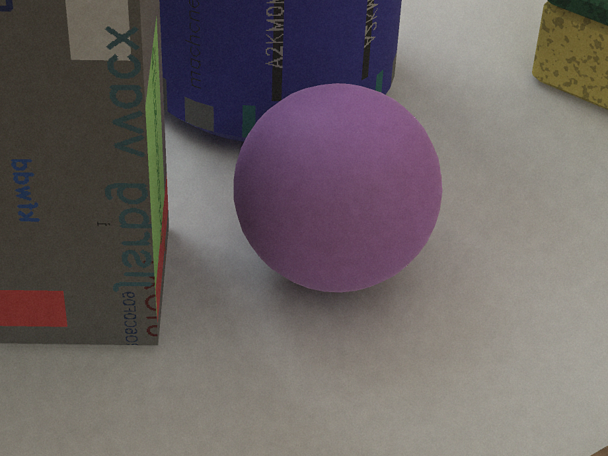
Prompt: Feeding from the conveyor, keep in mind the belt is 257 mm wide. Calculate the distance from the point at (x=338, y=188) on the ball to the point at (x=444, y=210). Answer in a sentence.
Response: The direct distance between the point at (x=338, y=188) on the ball and the point at (x=444, y=210) works out to 60 mm.

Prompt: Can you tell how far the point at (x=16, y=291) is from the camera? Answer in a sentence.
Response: The range from the camera to the point at (x=16, y=291) is 272 mm.

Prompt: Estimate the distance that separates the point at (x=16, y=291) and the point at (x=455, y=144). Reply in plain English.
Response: Straight-line distance, the point at (x=16, y=291) to the point at (x=455, y=144): 125 mm.

